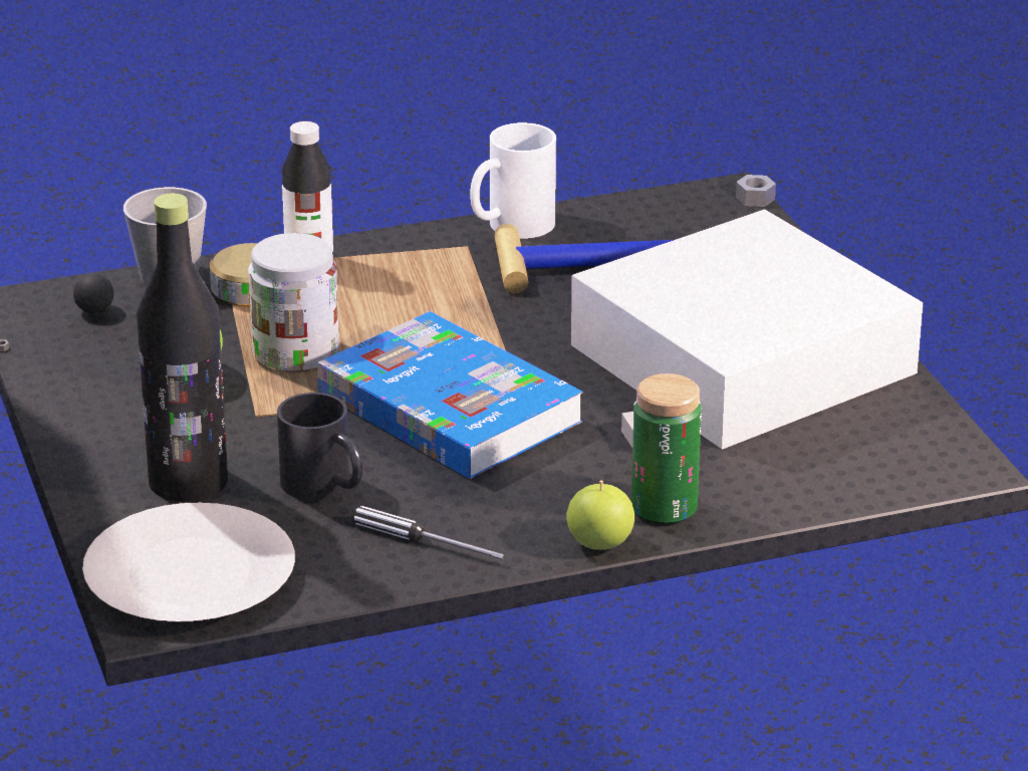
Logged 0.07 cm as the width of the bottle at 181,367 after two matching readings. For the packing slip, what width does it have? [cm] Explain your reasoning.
0.07 cm can't be right, so I'll go by the picture.
Depth: about 276.5 cm
Opposite edges: (140, 350), (220, 344)
Span in the image = sqrt((220 - 140)^2 + (350 - 344)^2) = 80 px
Focal length: about 2980 px
Physical span = depth * span in the image / focal length = 276.5 * 80 / 2980 = 7.4 cm
